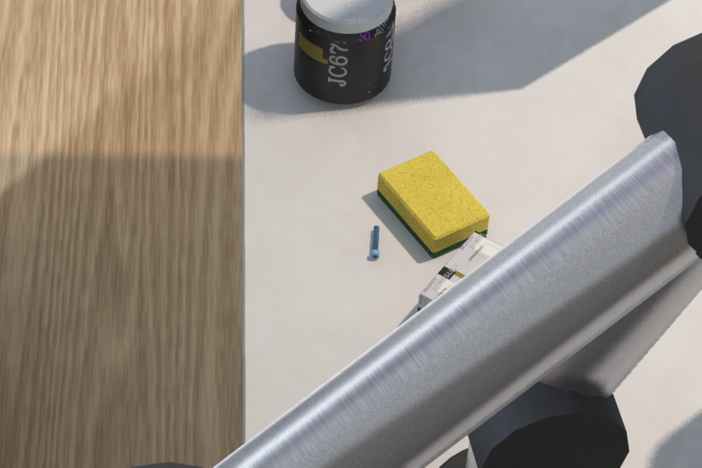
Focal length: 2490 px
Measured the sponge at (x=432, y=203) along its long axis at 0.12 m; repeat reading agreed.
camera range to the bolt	2.77 m
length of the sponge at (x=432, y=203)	0.12 m
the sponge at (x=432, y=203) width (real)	0.08 m
